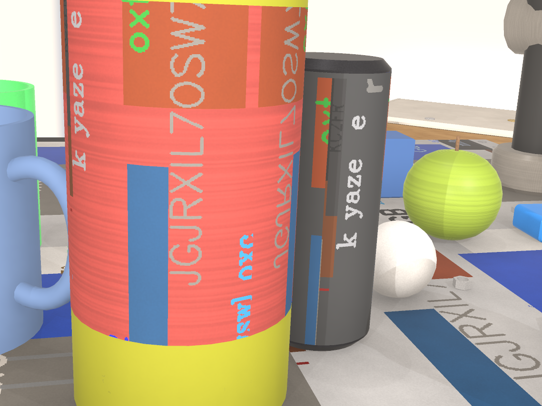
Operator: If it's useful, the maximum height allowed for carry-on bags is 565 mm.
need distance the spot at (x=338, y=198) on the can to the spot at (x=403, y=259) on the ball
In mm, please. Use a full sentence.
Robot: The vector from the spot at (x=338, y=198) on the can to the spot at (x=403, y=259) on the ball has a length of 84 mm.
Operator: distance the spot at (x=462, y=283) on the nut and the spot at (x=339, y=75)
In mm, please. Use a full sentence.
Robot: Measured in 3D, the distance from the spot at (x=462, y=283) on the nut to the spot at (x=339, y=75) is 174 mm.
